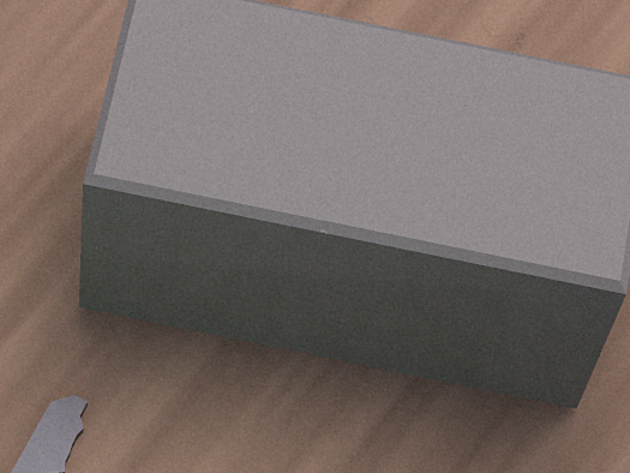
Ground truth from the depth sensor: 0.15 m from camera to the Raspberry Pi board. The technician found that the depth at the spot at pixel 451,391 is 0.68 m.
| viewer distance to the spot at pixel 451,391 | 0.68 m |
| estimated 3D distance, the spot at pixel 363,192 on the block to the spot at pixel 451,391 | 0.07 m |
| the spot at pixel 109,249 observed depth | 0.65 m |
